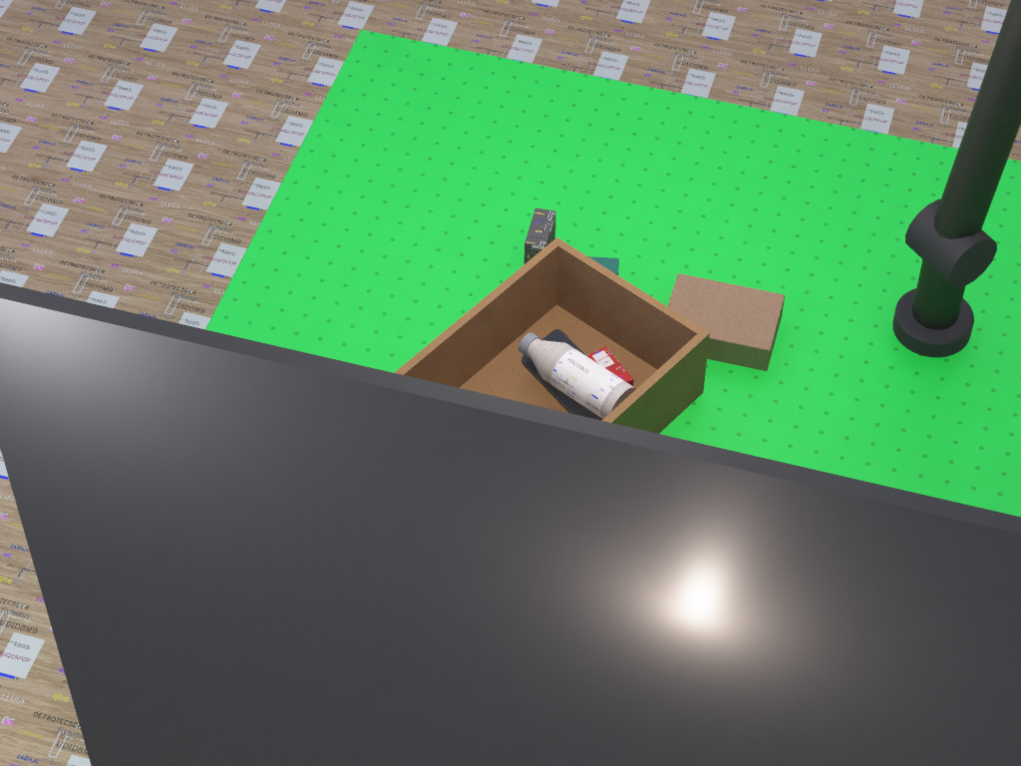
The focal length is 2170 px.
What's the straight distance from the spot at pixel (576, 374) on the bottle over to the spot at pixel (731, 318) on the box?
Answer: Estimated: 0.9 feet.
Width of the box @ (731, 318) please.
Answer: Around 0.4 feet across.
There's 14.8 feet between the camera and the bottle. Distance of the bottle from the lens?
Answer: 14.8 feet.
